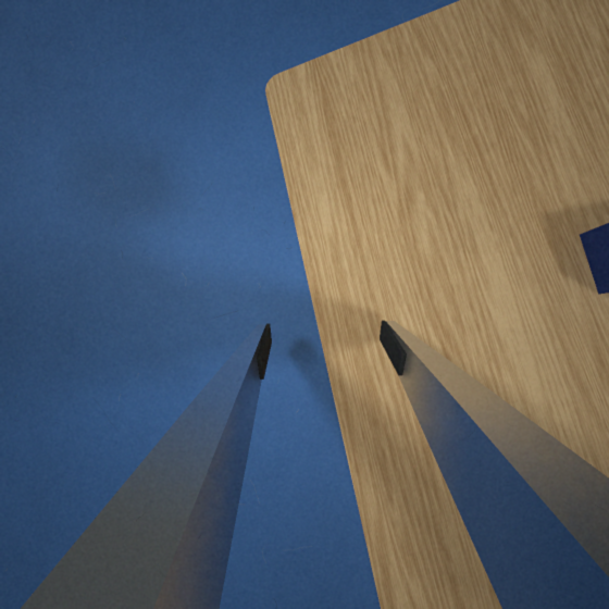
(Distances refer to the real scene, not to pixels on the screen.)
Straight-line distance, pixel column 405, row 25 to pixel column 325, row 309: 18.8 centimeters.
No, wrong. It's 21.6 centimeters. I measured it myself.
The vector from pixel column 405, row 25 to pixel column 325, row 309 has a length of 21.6 centimeters.
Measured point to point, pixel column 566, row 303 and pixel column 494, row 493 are 13.8 centimeters apart.
